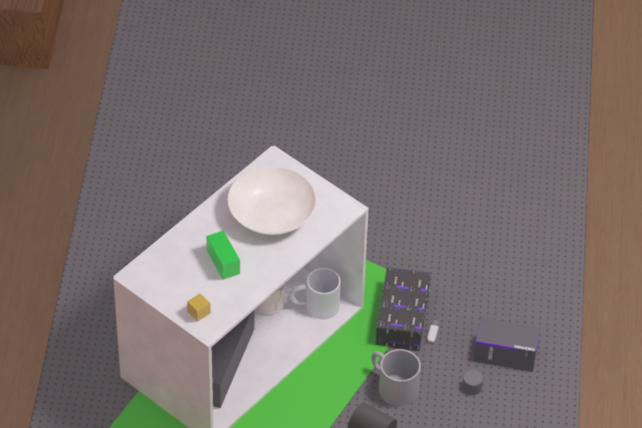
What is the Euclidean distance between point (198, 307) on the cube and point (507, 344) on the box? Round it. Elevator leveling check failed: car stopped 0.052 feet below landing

2 feet

